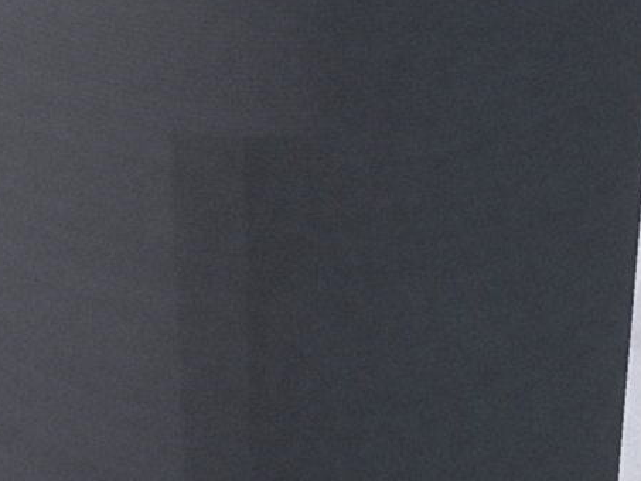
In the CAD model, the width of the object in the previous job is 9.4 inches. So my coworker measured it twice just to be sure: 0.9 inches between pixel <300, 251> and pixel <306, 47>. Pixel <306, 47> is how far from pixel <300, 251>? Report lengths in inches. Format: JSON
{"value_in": 0.9}
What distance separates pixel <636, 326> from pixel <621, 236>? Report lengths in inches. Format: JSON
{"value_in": 25.8}
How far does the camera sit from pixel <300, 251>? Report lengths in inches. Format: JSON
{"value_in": 10}
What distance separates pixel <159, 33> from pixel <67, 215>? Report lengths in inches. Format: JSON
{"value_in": 1}
